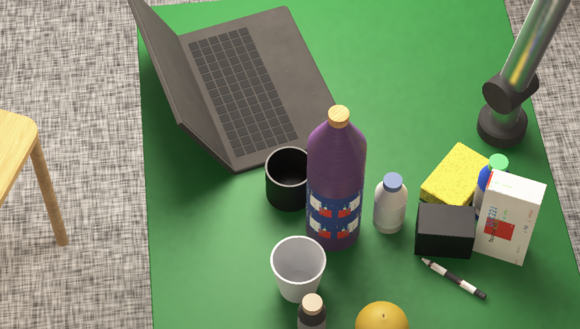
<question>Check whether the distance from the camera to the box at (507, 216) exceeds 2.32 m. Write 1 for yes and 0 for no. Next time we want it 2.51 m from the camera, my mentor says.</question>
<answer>0</answer>
